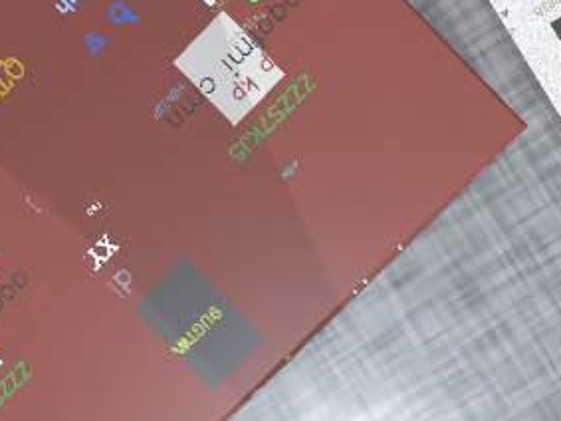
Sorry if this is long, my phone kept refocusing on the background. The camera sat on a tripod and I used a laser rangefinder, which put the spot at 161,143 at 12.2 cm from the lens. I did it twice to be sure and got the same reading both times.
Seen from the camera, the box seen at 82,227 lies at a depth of 12.4 cm.
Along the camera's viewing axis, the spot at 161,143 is 12.2 cm out.
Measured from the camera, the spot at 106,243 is 12.4 cm away.
